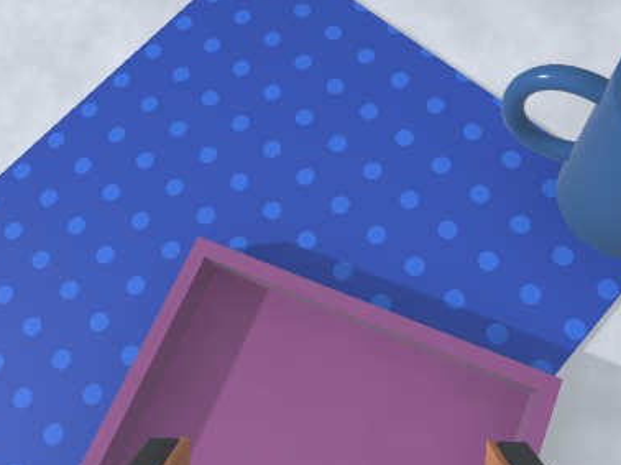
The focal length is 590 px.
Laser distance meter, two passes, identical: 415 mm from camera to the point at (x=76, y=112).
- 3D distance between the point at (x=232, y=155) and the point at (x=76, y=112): 117 mm
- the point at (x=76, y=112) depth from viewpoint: 415 mm
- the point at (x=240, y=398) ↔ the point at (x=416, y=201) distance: 153 mm
